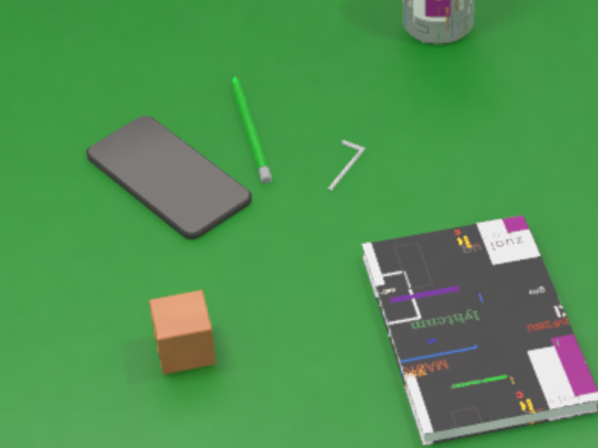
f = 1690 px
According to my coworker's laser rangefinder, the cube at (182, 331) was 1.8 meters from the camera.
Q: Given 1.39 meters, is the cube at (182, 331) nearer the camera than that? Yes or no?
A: no
